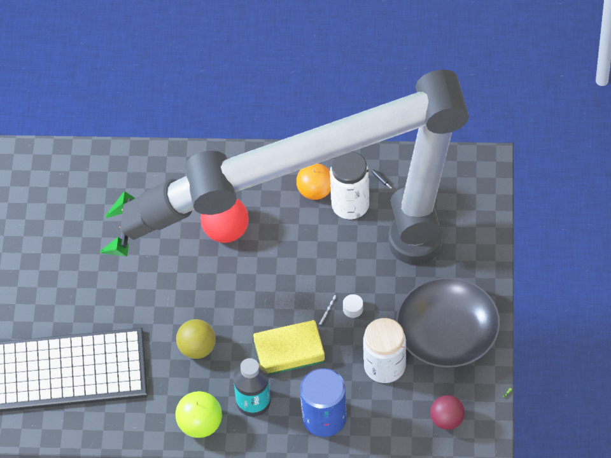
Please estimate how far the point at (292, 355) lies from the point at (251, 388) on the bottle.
Straight-line distance, the point at (251, 388) on the bottle to the point at (292, 355): 0.13 metres.

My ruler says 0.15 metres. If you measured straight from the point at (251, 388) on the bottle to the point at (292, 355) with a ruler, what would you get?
In the real scene, the point at (251, 388) on the bottle and the point at (292, 355) are separated by 0.15 metres, point to point.

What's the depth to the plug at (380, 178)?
Seen from the camera, the plug at (380, 178) lies at a depth of 5.25 metres.

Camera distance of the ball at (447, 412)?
Measured from the camera, the ball at (447, 412) is 4.91 metres away.

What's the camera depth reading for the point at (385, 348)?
The distance from the camera to the point at (385, 348) is 4.91 metres.

